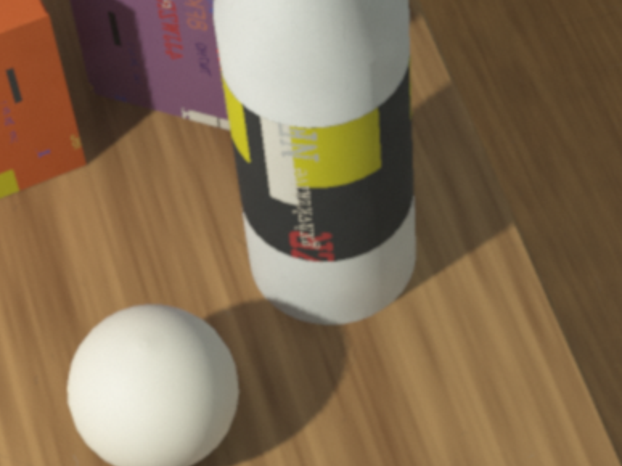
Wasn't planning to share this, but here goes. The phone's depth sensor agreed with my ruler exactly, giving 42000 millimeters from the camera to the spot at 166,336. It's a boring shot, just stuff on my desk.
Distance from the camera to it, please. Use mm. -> I think there's been a mix-up: it looks like 673 millimeters, not 42000 millimeters.
